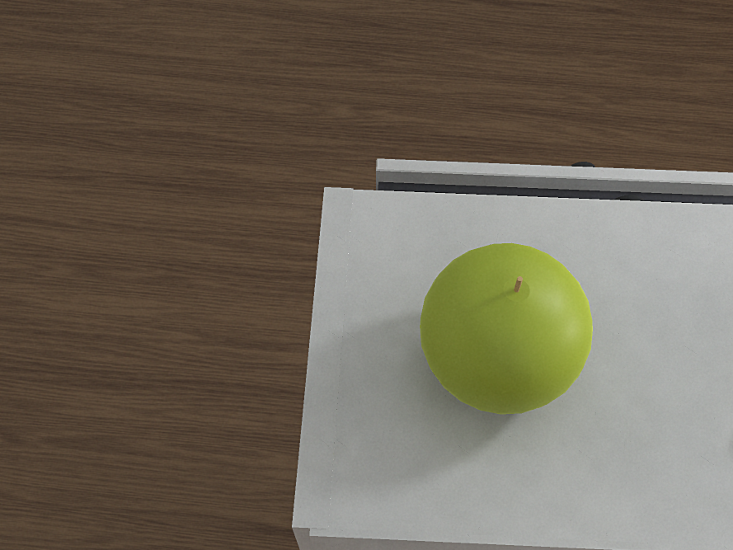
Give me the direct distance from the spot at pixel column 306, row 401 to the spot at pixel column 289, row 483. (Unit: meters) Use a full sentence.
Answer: Taking depth into account, the spot at pixel column 306, row 401 and the spot at pixel column 289, row 483 are 1.33m apart.
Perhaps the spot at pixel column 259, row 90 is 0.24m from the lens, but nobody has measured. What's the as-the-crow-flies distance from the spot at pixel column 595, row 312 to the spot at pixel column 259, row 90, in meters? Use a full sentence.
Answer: The Euclidean distance from the spot at pixel column 595, row 312 to the spot at pixel column 259, row 90 measures 1.9m.
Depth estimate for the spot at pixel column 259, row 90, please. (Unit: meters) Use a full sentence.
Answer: Along the camera's viewing axis, the spot at pixel column 259, row 90 is 2.24m out.
